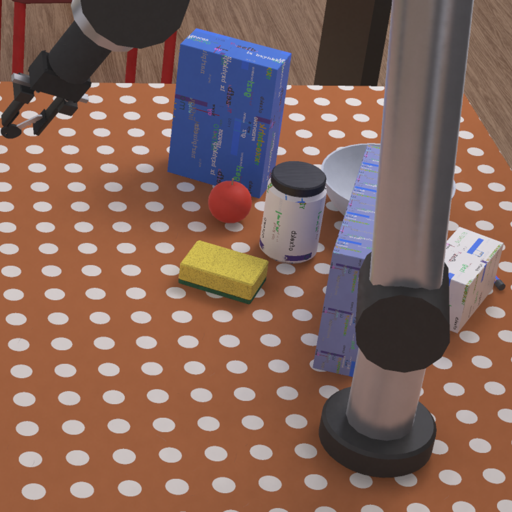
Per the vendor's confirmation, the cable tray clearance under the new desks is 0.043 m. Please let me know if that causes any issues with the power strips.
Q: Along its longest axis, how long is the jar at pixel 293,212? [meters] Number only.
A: 0.14
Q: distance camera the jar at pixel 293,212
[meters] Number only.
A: 2.08
